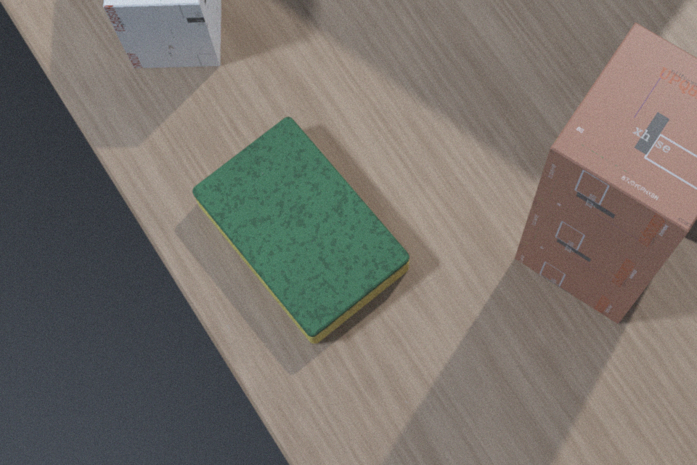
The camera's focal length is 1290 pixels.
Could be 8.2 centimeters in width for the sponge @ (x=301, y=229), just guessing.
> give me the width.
7.5 centimeters
